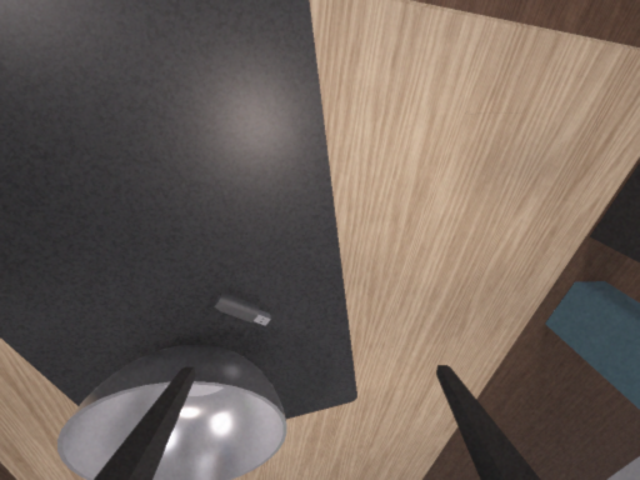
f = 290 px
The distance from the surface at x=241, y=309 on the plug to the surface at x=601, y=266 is 188.5 cm.
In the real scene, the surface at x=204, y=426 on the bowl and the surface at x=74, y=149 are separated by 25.7 cm, point to point.
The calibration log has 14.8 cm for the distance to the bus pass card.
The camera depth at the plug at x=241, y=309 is 21.8 cm.
